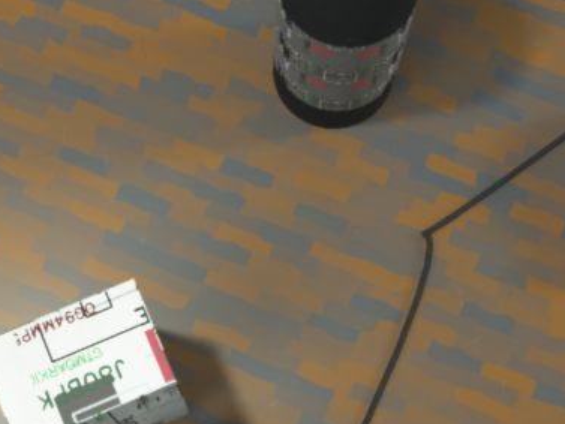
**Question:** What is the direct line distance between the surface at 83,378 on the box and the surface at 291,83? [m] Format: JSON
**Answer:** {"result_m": 0.272}

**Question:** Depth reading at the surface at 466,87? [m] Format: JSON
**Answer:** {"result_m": 0.964}

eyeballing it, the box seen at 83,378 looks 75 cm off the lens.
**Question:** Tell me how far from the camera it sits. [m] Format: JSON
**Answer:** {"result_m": 0.737}

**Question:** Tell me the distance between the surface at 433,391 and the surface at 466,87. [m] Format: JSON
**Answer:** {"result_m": 0.224}

